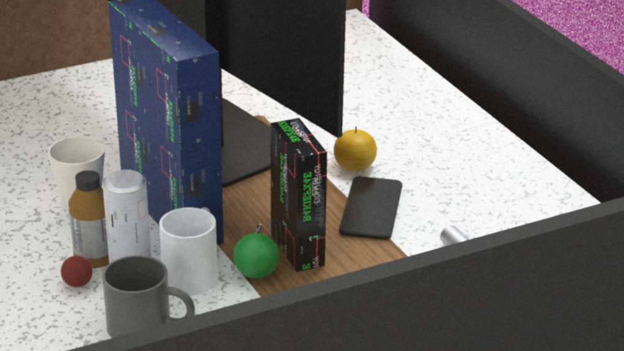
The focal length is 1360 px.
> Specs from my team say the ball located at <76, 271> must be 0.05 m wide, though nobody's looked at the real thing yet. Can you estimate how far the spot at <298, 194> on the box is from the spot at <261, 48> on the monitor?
Roughly 0.25 m.
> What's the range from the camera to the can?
1.65 m, roughly.
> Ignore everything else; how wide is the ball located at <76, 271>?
It's about 0.04 m across.
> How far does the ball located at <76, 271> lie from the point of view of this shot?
Depth: 1.67 m.
